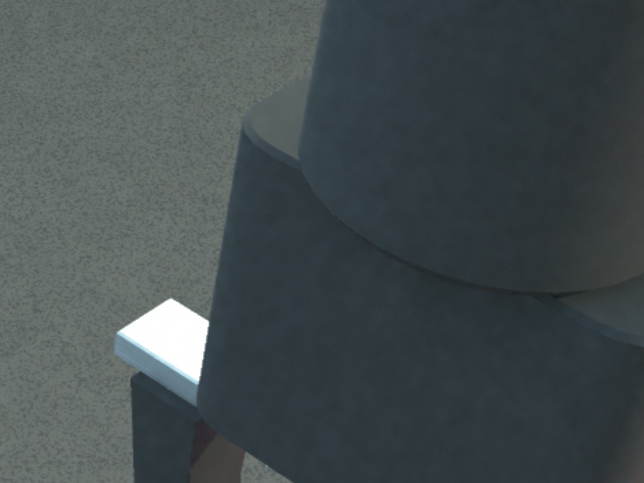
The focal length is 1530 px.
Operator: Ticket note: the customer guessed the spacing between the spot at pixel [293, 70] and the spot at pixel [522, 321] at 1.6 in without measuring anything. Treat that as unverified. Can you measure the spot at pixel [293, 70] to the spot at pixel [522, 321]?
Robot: 91.1 in
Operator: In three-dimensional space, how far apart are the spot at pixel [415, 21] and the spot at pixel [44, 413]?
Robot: 68.1 in
